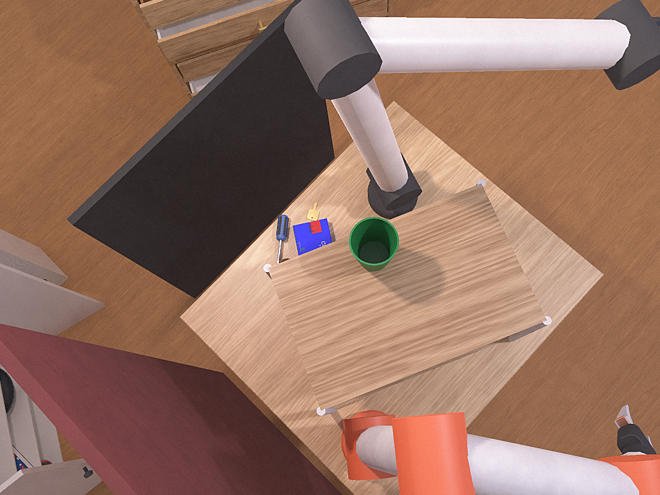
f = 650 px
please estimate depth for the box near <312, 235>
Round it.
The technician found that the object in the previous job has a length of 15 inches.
About 57 inches
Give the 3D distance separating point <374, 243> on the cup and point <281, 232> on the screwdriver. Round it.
About 14 inches
